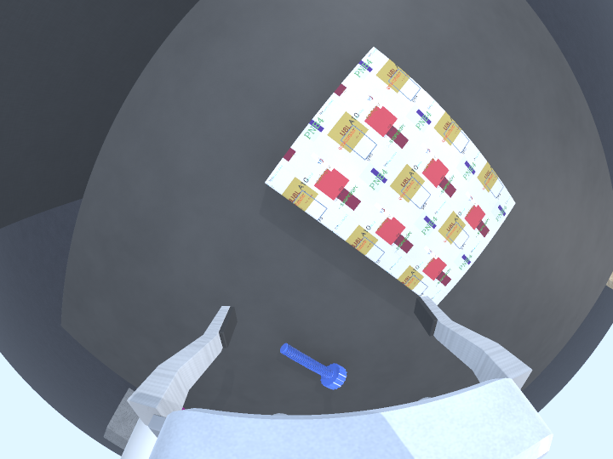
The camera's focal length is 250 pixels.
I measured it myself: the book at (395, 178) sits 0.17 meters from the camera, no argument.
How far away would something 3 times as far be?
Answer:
0.51 meters
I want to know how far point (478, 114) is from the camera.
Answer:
0.174 meters
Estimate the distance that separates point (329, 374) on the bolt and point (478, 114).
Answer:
0.29 meters
